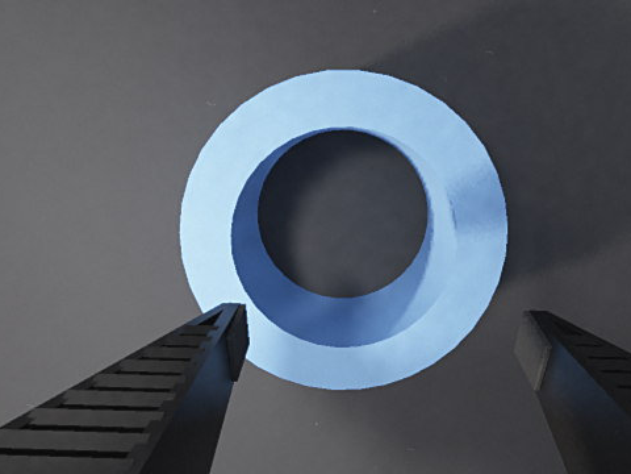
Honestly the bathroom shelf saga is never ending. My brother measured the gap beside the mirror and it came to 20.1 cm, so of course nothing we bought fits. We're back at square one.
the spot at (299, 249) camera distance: 19.3 cm
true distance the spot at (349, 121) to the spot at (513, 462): 19.4 cm
